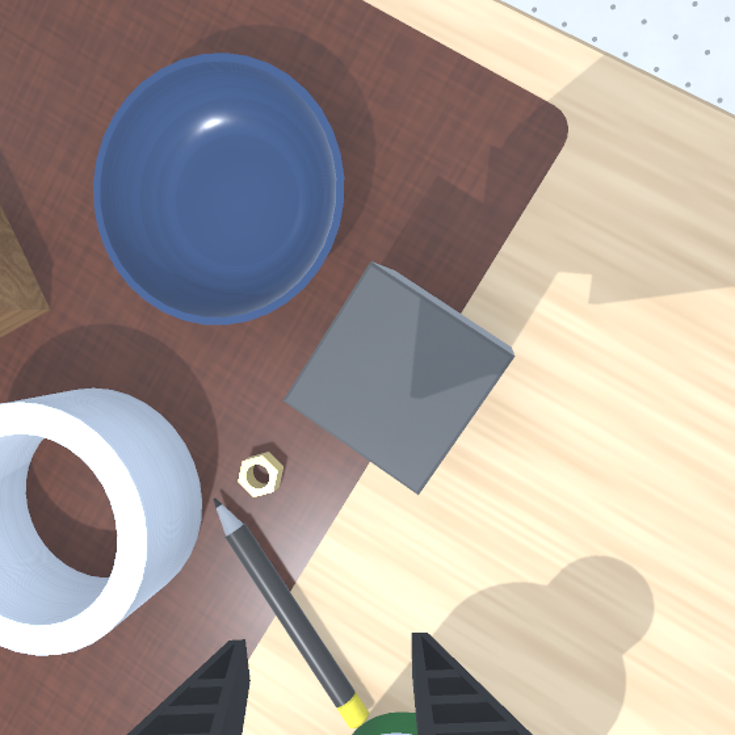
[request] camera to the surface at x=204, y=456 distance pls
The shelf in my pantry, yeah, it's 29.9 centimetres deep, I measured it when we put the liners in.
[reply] 29.8 centimetres
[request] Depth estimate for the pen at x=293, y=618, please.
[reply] 28.6 centimetres
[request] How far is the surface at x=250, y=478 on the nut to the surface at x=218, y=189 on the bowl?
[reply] 12.3 centimetres
